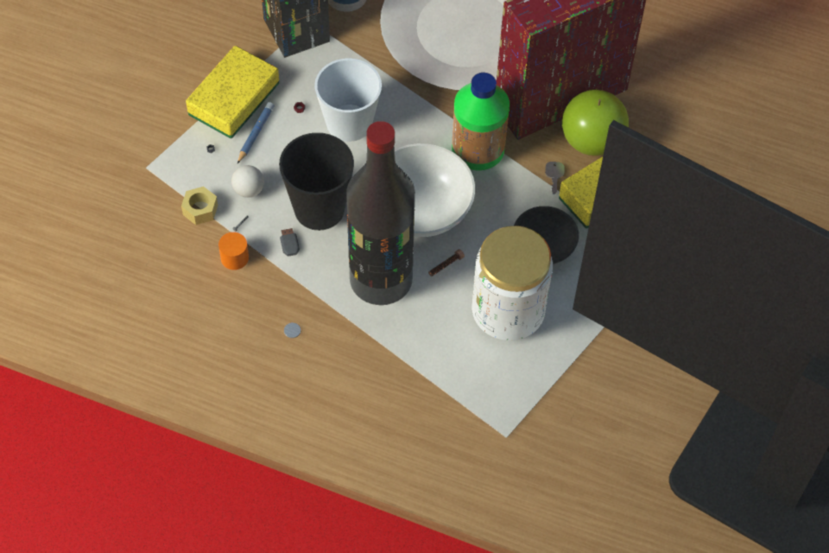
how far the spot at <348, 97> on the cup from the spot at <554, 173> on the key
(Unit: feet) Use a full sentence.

A string stretched from the spot at <348, 97> on the cup to the spot at <554, 173> on the key would measure 0.9 ft.

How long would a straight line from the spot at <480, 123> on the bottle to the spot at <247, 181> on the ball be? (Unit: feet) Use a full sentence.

The distance from the spot at <480, 123> on the bottle to the spot at <247, 181> on the ball is 1 ft.

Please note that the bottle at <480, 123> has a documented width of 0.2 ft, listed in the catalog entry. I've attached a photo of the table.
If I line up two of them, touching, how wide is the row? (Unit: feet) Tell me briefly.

That comes to 0.4 ft.

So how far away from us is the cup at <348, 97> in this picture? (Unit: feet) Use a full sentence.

Seen from the camera, the cup at <348, 97> lies at a depth of 6.6 ft.

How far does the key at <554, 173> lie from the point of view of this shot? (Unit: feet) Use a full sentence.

The camera sees the key at <554, 173> at a depth of 6.5 ft.

